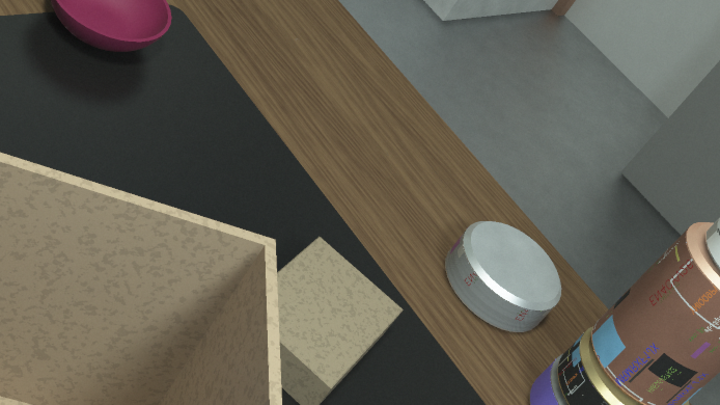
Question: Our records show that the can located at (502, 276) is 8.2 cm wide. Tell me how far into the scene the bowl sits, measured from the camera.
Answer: Approximately 94.9 cm.

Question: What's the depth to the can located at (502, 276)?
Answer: Approximately 85.4 cm.

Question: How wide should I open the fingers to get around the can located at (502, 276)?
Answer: 8.2 cm.

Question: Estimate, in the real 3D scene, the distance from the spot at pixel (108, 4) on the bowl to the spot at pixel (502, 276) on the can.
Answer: Approximately 37.6 cm.

